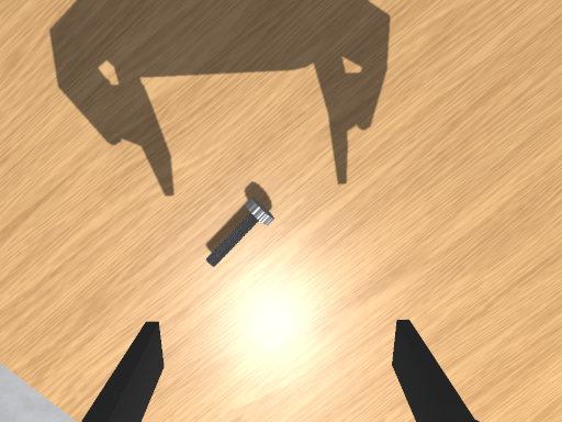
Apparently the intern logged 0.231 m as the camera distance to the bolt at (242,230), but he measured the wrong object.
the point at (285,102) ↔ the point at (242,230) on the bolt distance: 0.082 m
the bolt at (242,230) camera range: 0.226 m
